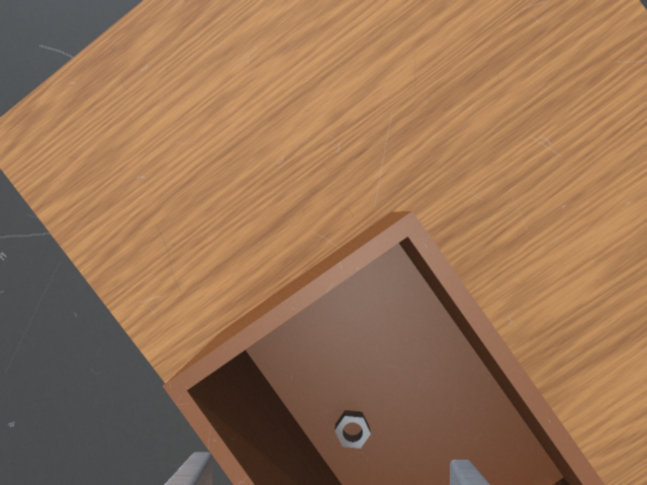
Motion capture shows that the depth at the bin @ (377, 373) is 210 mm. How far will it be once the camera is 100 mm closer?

110 mm

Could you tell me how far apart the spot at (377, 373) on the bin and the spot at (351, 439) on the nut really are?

29 mm

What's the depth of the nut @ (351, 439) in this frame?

208 mm

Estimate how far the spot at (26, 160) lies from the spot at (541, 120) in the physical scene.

216 mm

